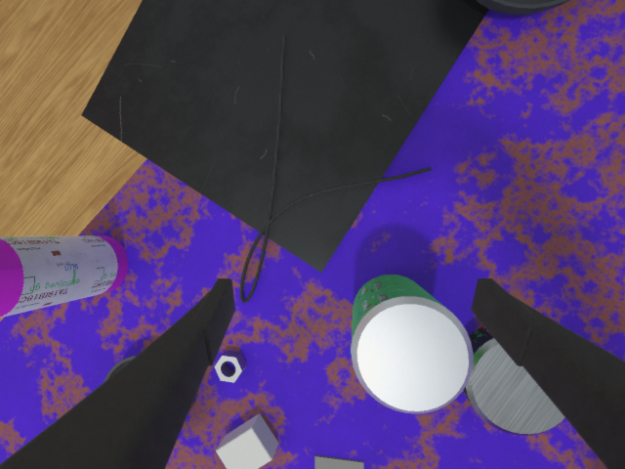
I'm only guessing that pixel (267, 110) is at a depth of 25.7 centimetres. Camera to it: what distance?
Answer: 30.6 centimetres
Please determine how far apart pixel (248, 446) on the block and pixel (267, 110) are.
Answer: 33.4 centimetres
